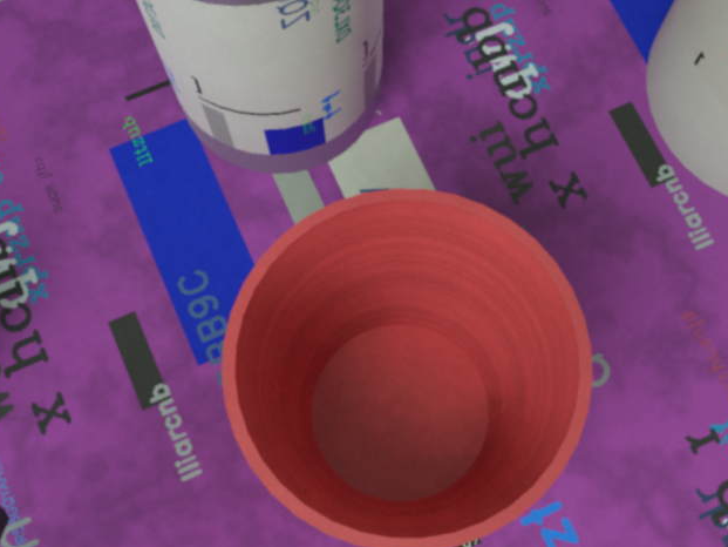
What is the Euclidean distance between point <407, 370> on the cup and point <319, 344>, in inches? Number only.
1.2
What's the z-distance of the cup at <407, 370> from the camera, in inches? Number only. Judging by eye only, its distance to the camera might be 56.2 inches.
11.3
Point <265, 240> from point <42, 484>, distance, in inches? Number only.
3.9
